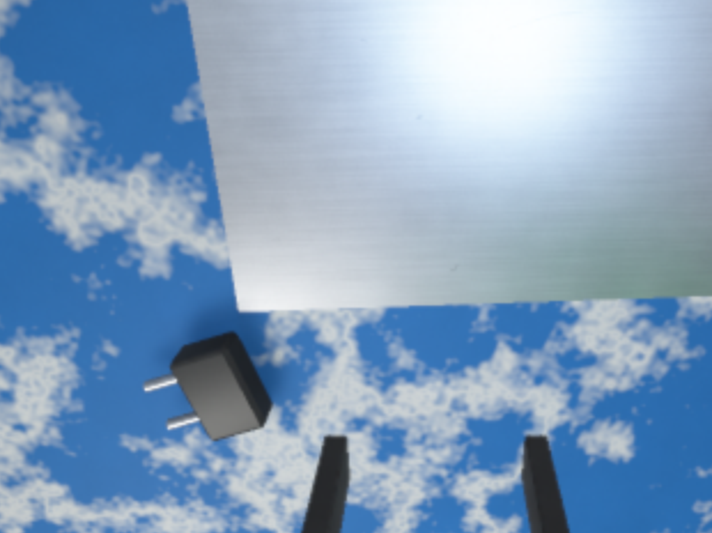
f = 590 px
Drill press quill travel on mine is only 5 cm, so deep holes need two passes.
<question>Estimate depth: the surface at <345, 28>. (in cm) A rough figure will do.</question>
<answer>19</answer>
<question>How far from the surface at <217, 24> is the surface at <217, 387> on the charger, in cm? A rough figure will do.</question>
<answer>13</answer>
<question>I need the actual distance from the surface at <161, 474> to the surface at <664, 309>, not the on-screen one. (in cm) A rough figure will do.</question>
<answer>22</answer>
